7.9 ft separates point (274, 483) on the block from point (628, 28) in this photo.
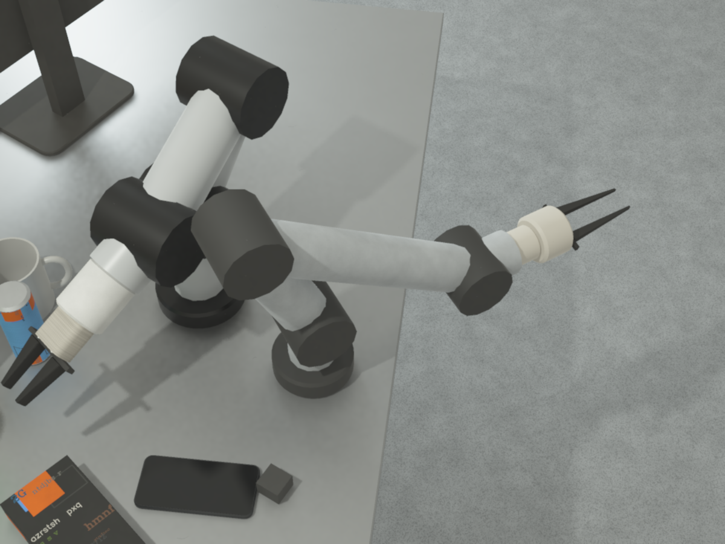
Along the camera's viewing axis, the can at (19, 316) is 4.3 ft out.
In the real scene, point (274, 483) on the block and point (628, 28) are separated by 7.9 ft, point to point.
